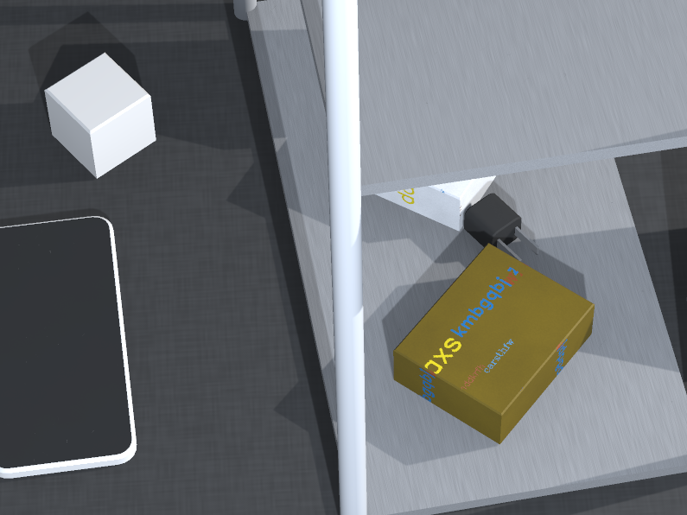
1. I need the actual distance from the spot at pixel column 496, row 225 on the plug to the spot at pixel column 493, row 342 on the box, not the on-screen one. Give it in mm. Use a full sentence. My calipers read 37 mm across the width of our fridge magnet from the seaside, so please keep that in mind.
The distance from the spot at pixel column 496, row 225 on the plug to the spot at pixel column 493, row 342 on the box is 82 mm.
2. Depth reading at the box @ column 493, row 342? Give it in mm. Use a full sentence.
Along the camera's viewing axis, the box @ column 493, row 342 is 1307 mm out.
